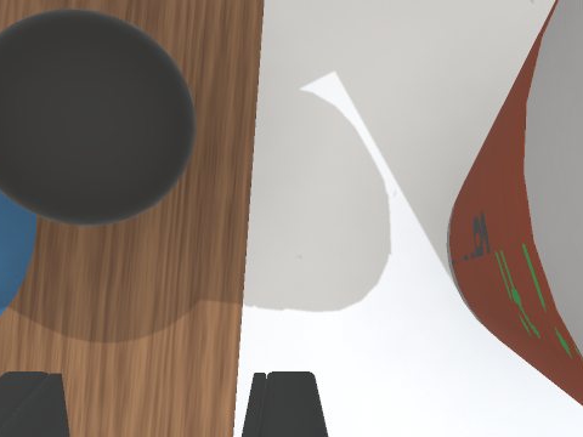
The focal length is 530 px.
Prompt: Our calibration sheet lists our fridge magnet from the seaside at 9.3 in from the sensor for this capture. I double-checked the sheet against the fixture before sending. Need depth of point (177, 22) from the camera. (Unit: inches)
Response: 6.9 in.

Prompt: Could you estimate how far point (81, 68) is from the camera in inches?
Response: 4.7 in.

